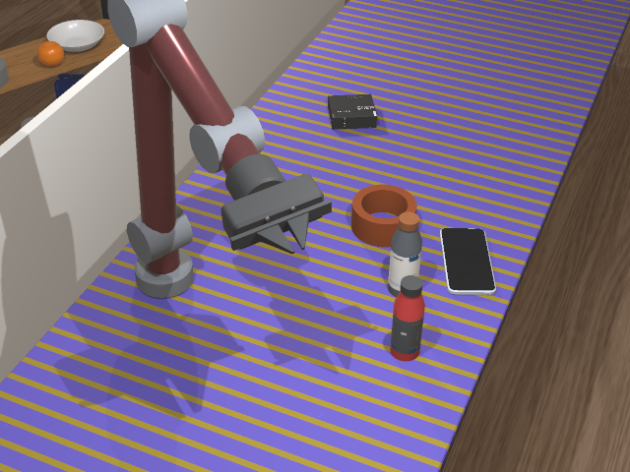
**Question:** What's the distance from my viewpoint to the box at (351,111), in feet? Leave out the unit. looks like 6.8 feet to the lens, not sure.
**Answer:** 6.2

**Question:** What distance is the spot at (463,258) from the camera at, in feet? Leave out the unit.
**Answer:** 5.2

